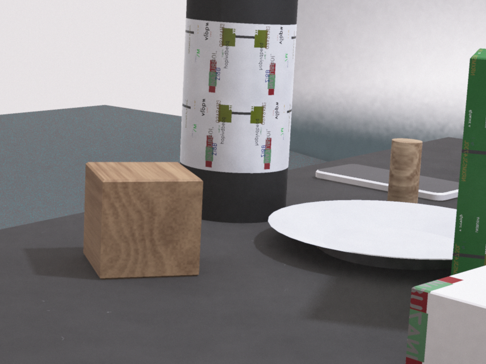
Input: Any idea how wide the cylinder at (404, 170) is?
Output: The cylinder at (404, 170): about 0.025 m.
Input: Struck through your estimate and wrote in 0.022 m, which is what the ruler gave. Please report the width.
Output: 0.022 m wide.
